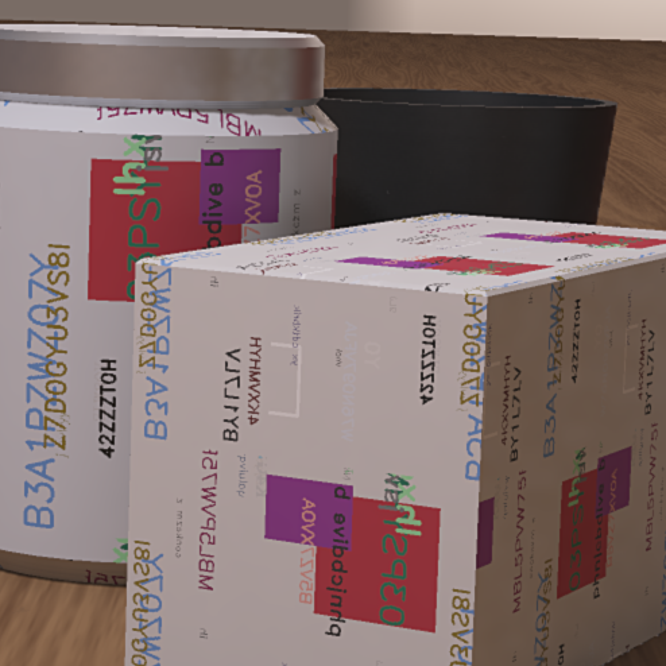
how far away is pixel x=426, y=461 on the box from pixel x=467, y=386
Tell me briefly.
Estimated: 15 millimetres.
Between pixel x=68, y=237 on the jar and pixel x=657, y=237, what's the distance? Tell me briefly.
The distance is about 121 millimetres.
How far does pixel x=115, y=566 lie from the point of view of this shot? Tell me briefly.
Depth: 579 millimetres.
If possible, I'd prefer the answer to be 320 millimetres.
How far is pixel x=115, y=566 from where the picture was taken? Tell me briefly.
It's about 579 millimetres away.
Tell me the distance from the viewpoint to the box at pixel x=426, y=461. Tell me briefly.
That's 475 millimetres.
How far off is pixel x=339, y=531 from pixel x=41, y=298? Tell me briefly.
Estimated: 117 millimetres.
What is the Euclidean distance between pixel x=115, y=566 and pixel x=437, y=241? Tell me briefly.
Somewhere around 99 millimetres.
